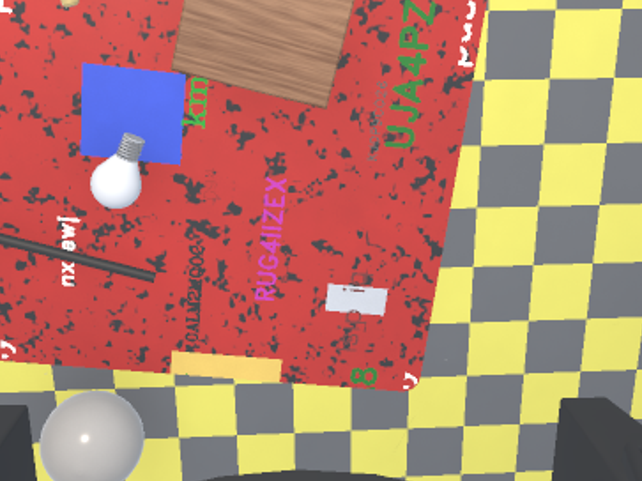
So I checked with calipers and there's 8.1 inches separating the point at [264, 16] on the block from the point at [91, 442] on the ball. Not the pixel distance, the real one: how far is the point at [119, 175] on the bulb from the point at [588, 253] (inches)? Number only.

9.2

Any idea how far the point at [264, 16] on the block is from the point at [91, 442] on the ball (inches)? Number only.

8.1

